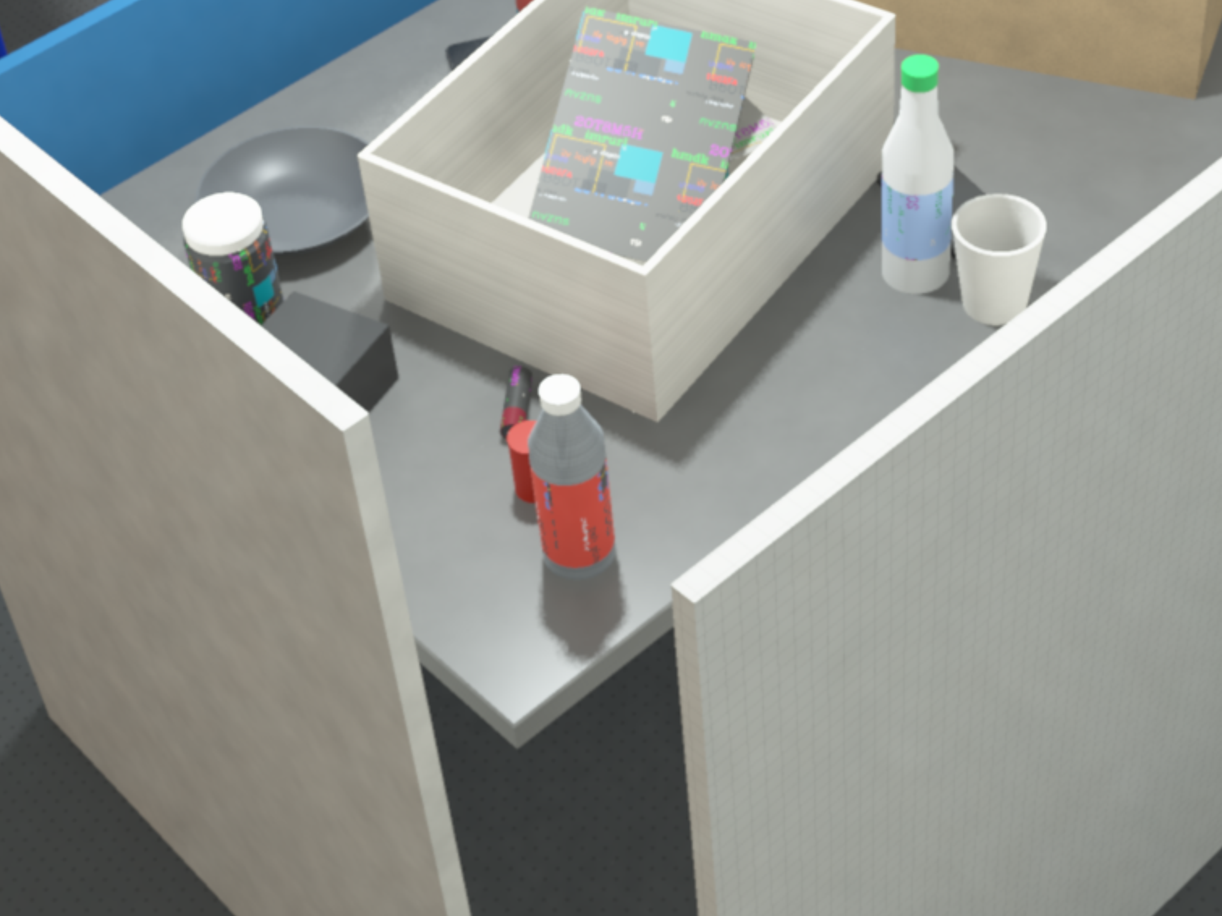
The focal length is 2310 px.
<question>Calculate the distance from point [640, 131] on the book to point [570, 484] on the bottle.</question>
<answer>approx. 0.42m</answer>
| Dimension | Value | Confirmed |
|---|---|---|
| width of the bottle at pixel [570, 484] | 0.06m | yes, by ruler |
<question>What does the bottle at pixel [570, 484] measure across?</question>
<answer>0.06m</answer>
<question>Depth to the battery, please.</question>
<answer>approx. 2.02m</answer>
